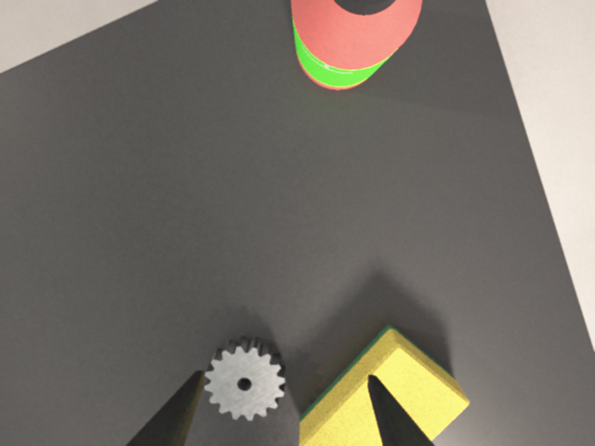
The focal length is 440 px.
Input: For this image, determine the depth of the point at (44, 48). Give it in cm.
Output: 103 centimetres.
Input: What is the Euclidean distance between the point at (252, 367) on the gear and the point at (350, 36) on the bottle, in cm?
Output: 22.1 centimetres.
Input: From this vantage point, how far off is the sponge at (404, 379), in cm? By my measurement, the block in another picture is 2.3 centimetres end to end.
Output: 28.5 centimetres.
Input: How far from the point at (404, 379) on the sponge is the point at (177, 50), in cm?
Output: 25.7 centimetres.
